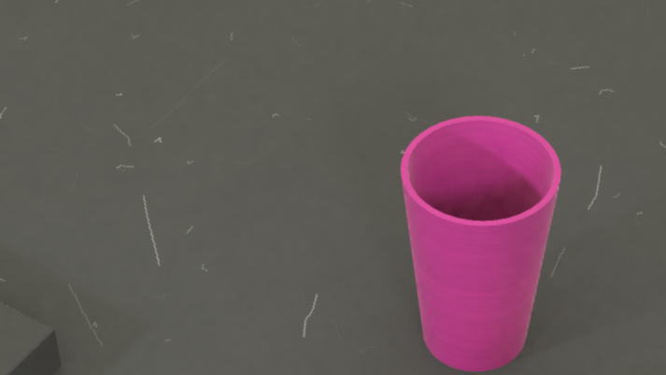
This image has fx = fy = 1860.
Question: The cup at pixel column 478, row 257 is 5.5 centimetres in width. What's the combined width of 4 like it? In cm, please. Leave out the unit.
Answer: 22

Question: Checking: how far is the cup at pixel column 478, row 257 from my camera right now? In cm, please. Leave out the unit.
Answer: 72.2

